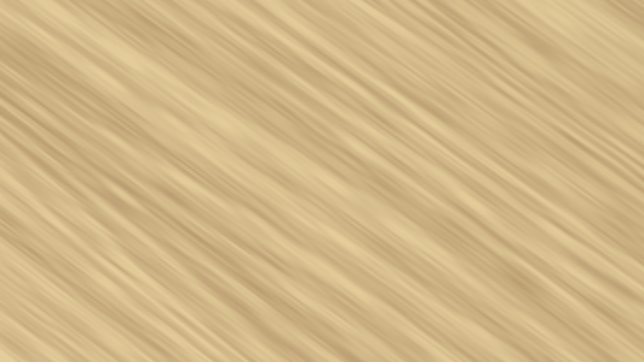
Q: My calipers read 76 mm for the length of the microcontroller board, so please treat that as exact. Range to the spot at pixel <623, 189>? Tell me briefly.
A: About 192 mm.
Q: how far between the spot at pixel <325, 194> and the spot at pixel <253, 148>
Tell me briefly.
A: That's roughly 17 mm.
